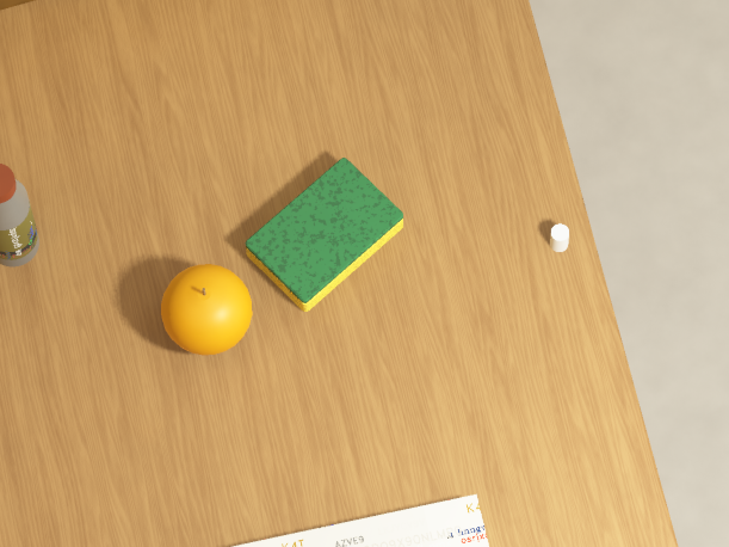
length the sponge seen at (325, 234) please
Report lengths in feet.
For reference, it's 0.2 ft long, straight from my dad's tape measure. 0.2 ft
